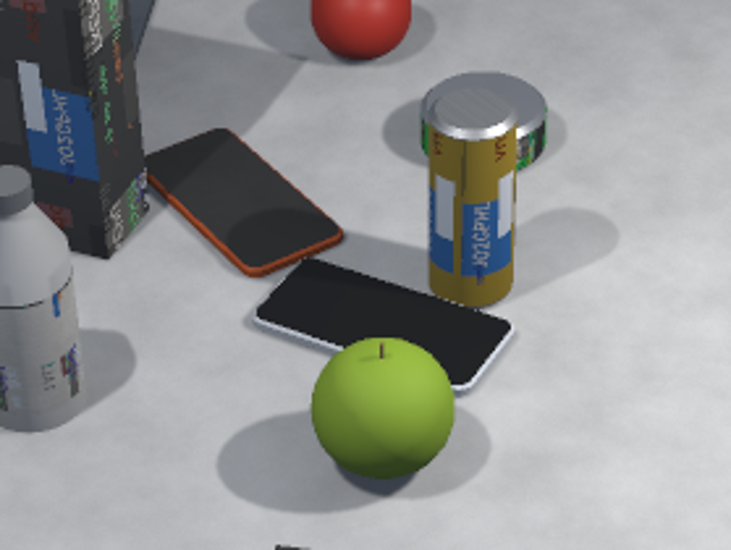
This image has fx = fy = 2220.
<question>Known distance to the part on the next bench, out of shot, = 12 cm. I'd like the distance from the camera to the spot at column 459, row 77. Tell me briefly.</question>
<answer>Along the camera's viewing axis, the spot at column 459, row 77 is 153 cm out.</answer>
